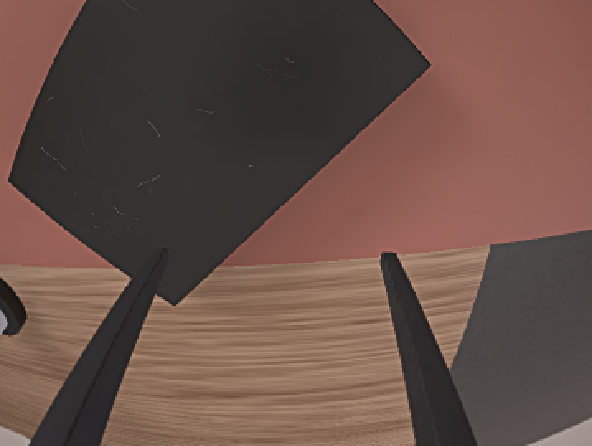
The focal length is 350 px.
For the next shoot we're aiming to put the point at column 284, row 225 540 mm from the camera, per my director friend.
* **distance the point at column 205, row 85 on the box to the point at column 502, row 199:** 195 mm
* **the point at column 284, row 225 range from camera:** 215 mm
